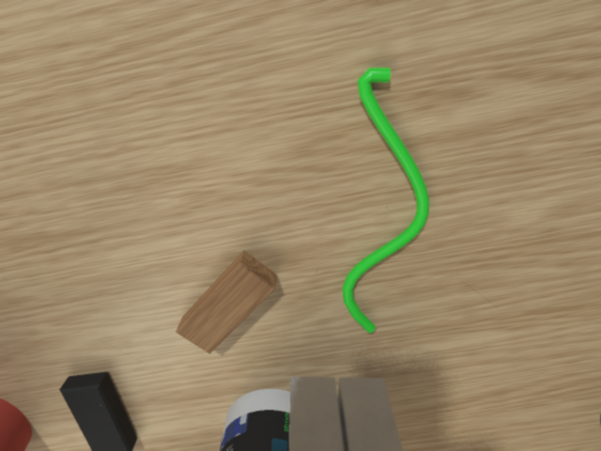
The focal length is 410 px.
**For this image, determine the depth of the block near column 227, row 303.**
7.8 inches

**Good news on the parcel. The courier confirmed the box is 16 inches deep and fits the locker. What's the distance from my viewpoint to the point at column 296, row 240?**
7.8 inches

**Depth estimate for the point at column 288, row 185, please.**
7.4 inches

